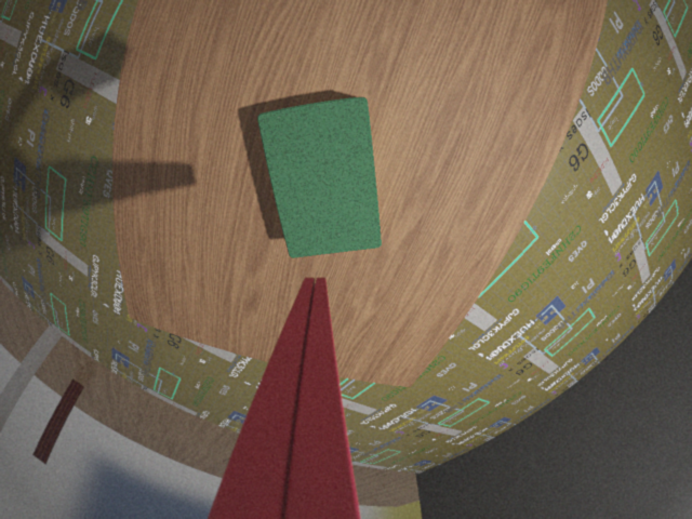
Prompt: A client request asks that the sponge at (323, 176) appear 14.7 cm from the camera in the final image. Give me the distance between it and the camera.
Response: 18.2 cm

